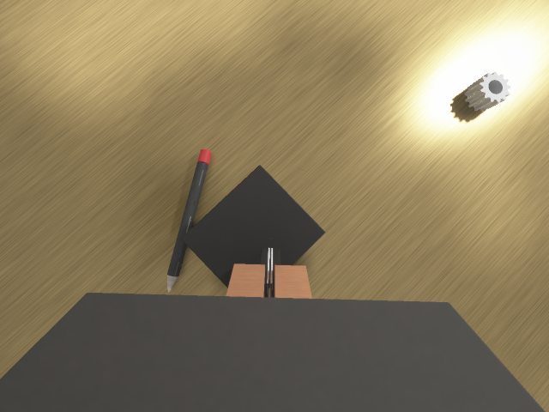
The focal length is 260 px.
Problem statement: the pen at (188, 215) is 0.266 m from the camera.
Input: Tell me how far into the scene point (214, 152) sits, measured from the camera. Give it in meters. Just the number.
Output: 0.285
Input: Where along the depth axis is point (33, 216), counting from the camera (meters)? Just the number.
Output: 0.269
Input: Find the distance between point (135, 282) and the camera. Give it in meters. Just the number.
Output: 0.269
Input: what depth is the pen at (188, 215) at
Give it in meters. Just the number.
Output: 0.266
